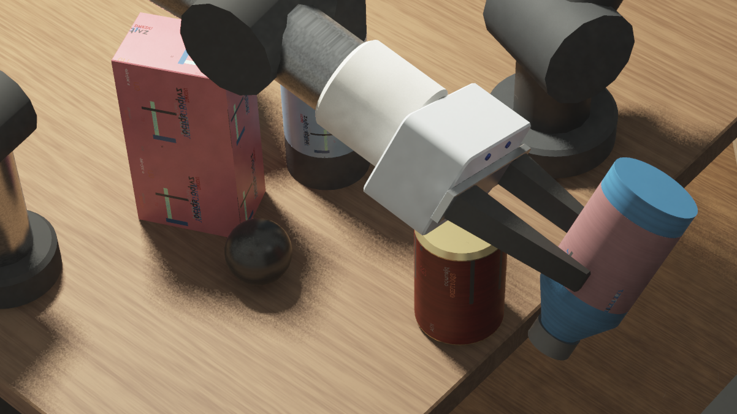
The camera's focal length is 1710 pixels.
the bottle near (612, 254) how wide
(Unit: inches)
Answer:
approximately 2.2 inches
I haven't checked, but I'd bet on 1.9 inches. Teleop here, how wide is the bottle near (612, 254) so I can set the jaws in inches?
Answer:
approximately 2.2 inches
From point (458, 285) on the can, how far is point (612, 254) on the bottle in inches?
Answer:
approximately 13.7 inches
